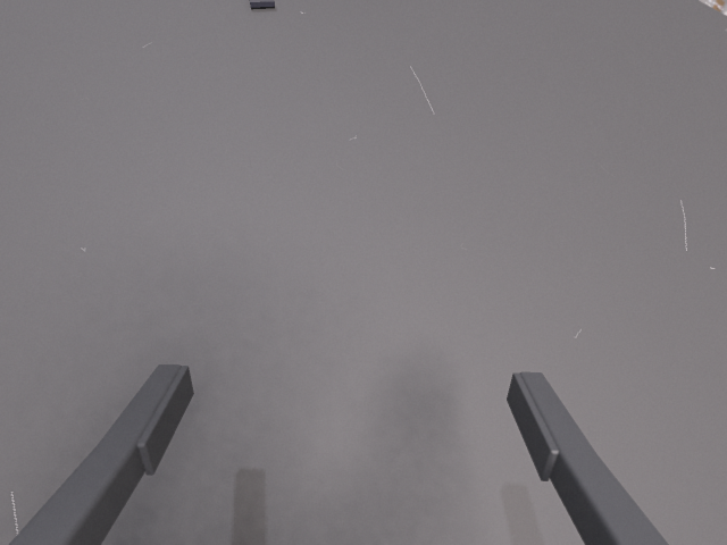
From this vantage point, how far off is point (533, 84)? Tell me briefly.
Its depth is about 25.6 cm.
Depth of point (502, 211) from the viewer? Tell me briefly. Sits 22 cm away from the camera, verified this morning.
The camera is 22 cm from point (502, 211).
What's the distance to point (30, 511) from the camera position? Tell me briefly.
The depth is 15.1 cm.
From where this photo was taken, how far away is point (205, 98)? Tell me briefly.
Depth: 22.4 cm.
